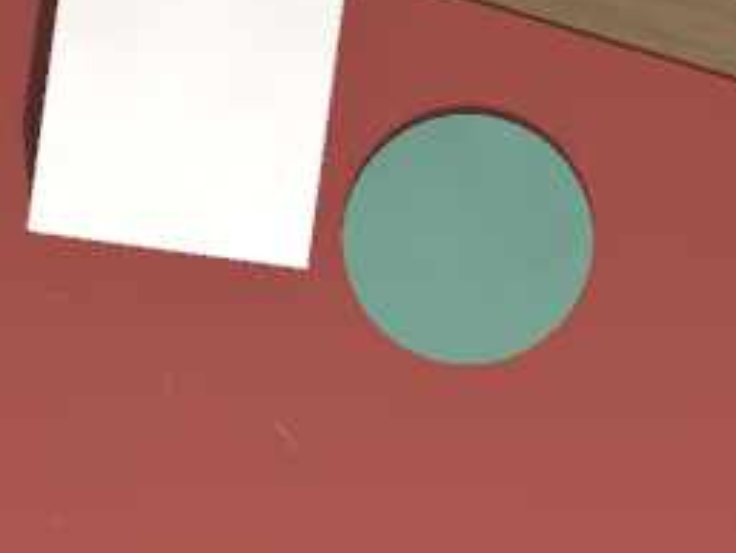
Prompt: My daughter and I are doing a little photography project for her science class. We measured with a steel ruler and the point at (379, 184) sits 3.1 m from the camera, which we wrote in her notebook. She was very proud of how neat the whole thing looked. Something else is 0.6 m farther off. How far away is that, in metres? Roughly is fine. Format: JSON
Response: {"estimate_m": 3.7}

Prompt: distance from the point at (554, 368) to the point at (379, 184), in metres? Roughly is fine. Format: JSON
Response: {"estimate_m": 0.1}

